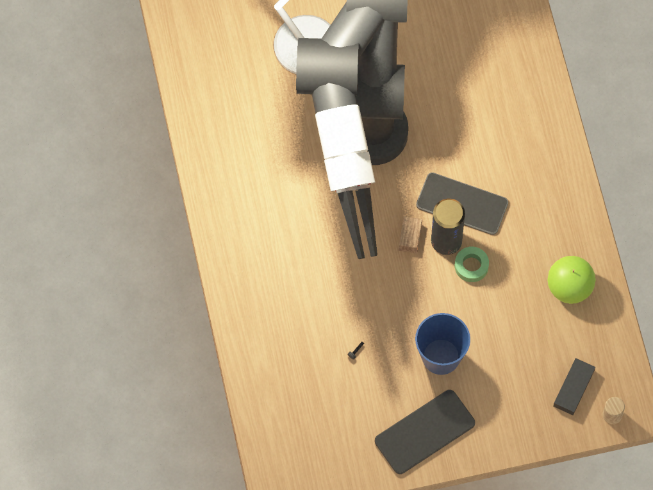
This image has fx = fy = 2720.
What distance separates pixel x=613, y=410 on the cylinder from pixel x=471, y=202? 0.45 metres.
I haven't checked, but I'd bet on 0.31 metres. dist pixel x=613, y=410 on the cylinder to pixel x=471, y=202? 0.45 metres.
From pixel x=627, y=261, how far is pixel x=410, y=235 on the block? 1.13 metres.
